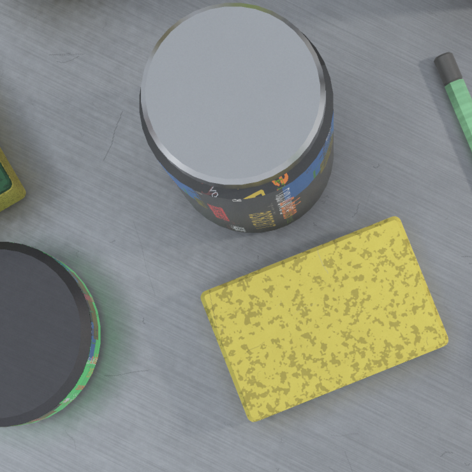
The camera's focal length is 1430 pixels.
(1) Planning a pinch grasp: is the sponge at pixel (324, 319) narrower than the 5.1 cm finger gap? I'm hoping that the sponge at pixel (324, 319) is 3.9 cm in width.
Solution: No
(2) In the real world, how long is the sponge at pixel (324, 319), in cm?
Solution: 9.9 cm
